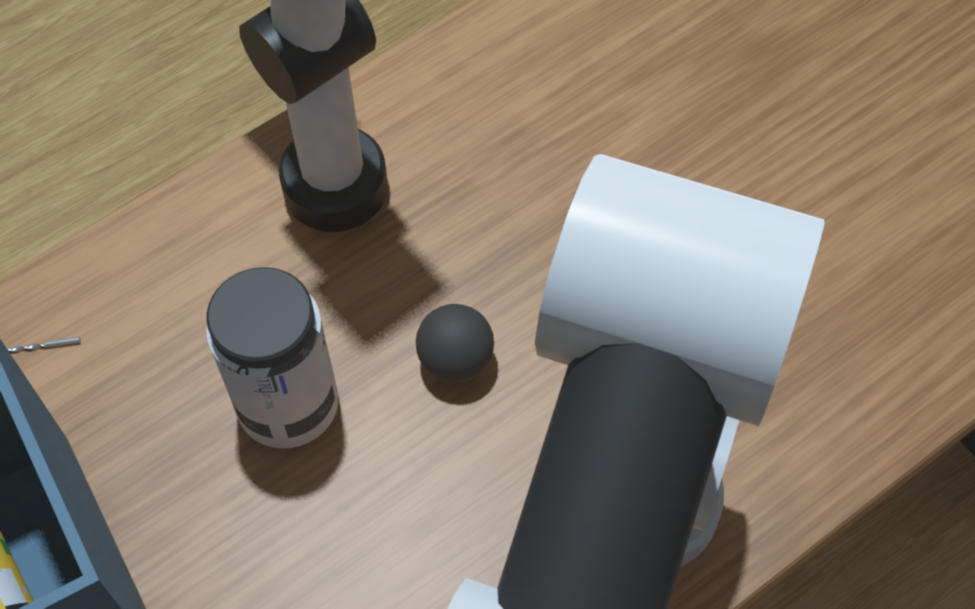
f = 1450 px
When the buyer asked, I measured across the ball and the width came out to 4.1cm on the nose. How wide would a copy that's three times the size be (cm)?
12.3cm
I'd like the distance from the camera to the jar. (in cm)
67.9cm
